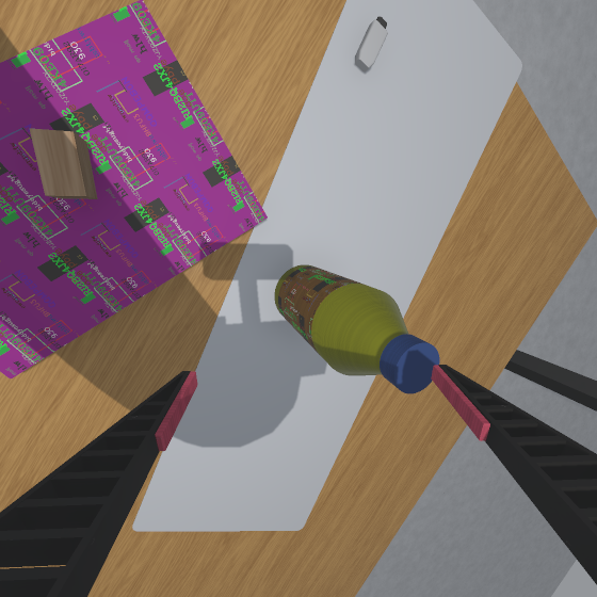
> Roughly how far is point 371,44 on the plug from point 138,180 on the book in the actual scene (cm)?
about 24.2 cm
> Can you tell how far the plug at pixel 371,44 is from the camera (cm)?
about 25.8 cm
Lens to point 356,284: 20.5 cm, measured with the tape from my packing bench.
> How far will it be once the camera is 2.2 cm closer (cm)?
18.3 cm
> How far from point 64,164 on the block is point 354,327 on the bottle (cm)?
about 21.6 cm
